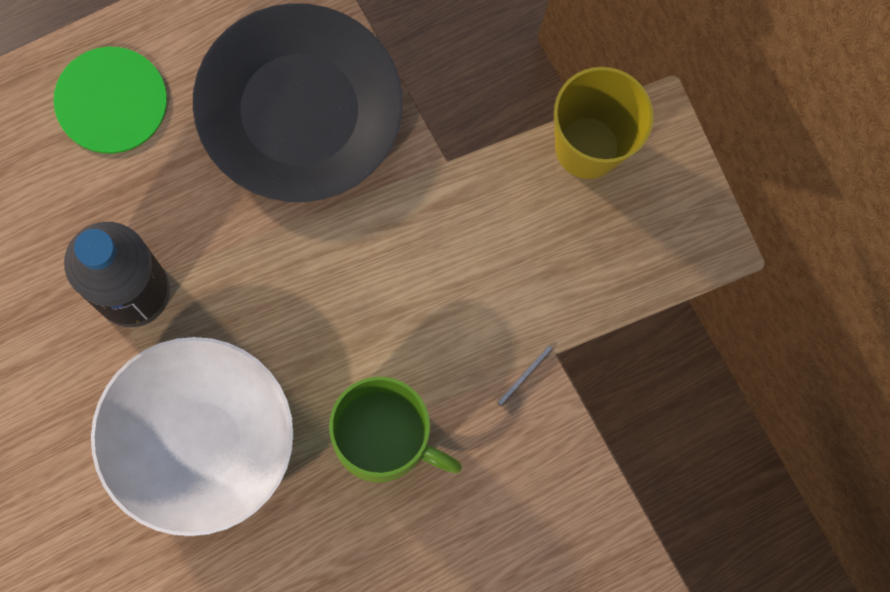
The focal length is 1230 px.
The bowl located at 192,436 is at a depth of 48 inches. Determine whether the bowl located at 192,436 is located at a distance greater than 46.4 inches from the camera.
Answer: yep
